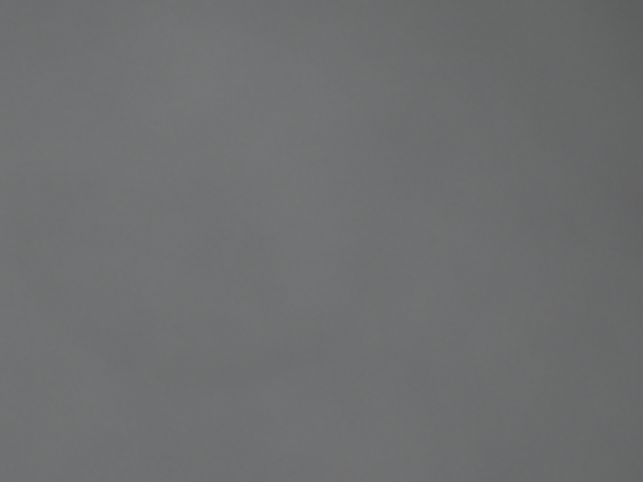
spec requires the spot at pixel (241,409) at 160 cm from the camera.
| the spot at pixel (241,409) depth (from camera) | 22.3 cm |
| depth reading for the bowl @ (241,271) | 21 cm |
